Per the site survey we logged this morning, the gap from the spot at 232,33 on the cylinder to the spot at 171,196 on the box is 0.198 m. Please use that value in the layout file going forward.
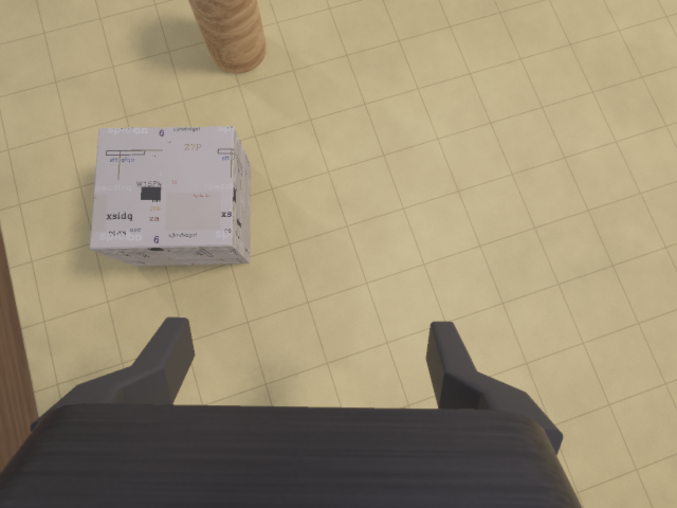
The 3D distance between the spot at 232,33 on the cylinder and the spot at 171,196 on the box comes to 0.198 m.
